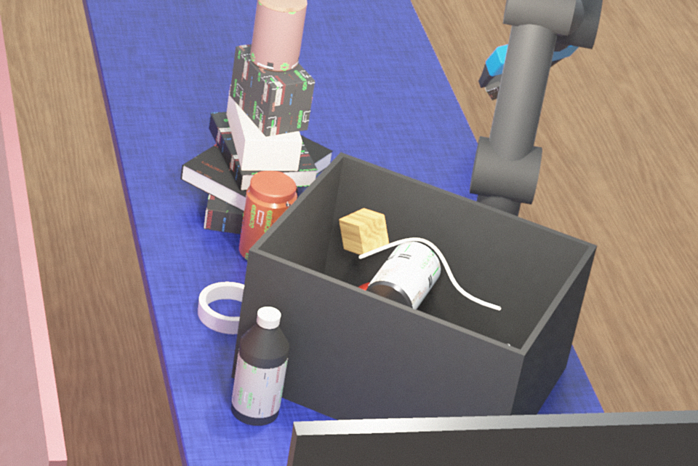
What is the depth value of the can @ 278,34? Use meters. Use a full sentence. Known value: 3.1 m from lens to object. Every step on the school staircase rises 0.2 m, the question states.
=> The camera sees the can @ 278,34 at a depth of 3.1 m.
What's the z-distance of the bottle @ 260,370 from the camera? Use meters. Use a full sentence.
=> The distance from the camera to the bottle @ 260,370 is 2.8 m.
